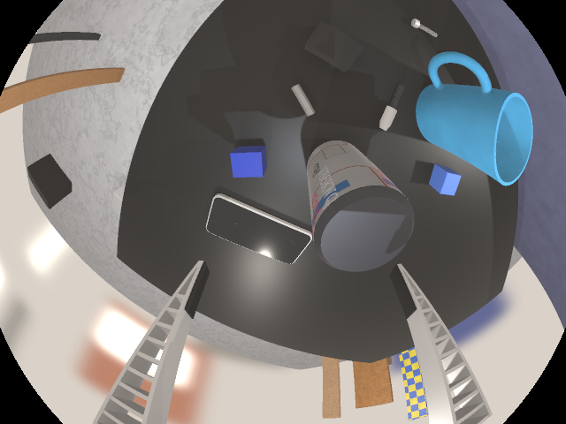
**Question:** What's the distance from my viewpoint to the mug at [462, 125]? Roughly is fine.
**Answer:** ~4 inches

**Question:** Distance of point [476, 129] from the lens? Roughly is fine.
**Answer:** ~3 inches

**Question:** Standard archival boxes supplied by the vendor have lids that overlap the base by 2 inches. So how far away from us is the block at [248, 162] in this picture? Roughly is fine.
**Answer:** ~7 inches

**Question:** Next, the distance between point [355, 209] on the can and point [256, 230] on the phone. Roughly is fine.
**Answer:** ~7 inches

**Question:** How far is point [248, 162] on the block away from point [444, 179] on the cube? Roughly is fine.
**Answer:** ~9 inches

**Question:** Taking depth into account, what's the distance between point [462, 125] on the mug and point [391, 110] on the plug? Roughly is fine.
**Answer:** ~3 inches

